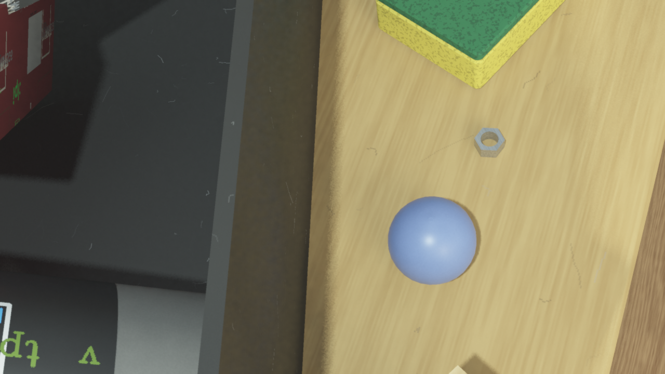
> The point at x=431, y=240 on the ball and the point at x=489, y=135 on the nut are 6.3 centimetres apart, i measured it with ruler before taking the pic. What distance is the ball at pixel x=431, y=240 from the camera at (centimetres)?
about 34.9 cm
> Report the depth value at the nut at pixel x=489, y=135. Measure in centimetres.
about 39.5 cm
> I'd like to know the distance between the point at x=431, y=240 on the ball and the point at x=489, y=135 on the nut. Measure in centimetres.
6.3 cm
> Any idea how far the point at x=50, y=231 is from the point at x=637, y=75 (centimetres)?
about 21.6 cm
